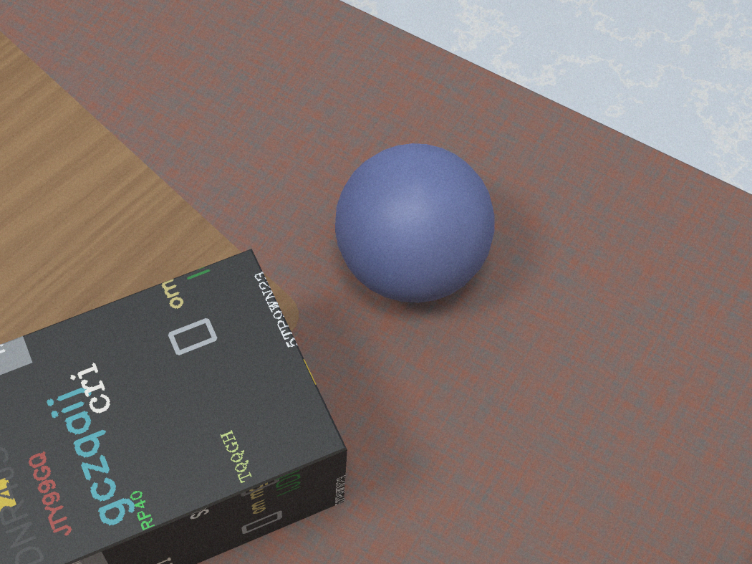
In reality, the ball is 6 centimetres wide.
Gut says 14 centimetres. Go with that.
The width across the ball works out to 6 centimetres.
